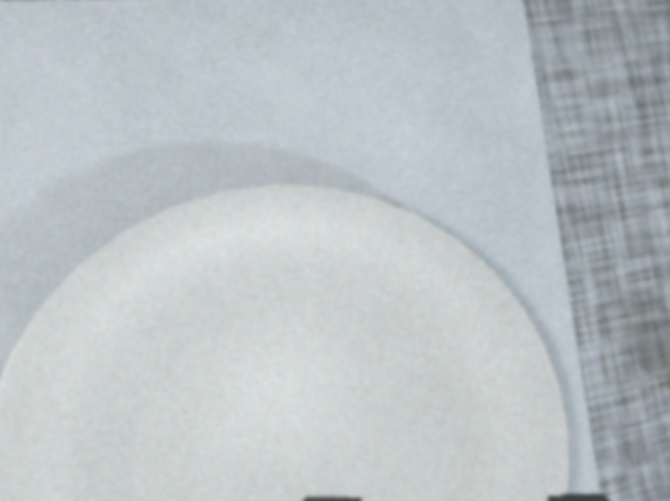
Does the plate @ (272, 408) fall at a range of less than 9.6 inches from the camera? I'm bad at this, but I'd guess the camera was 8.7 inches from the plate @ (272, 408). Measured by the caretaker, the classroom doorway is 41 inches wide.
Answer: no
